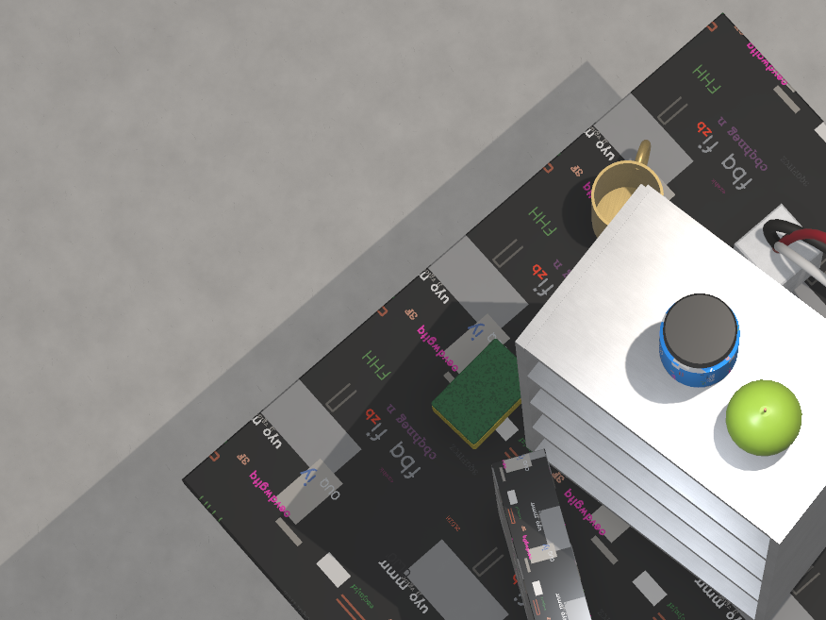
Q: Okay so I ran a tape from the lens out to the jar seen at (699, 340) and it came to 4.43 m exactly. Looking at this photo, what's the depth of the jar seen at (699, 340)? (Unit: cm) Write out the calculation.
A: Distance = 443.0 cm (from the question)
There's nothing to calculate: the depth is 443.0 cm.
